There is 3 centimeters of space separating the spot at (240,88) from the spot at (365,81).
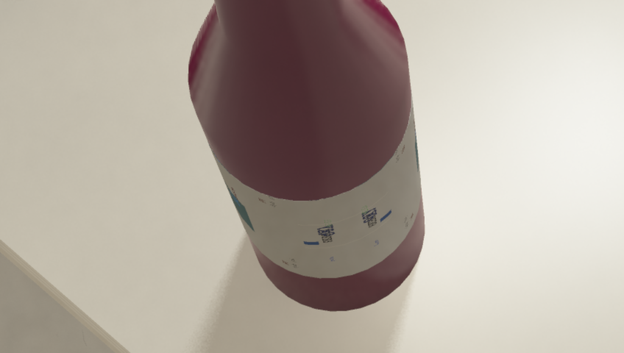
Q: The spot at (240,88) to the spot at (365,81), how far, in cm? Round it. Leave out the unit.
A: 3
